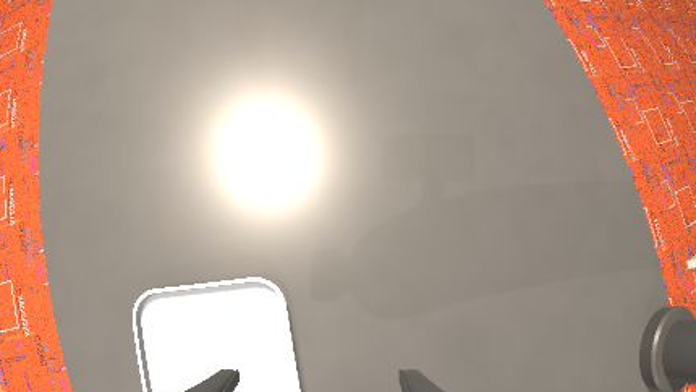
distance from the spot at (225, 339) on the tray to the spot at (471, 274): 18.9 centimetres
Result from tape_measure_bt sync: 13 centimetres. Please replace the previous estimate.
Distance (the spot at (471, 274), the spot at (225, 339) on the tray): 13 centimetres
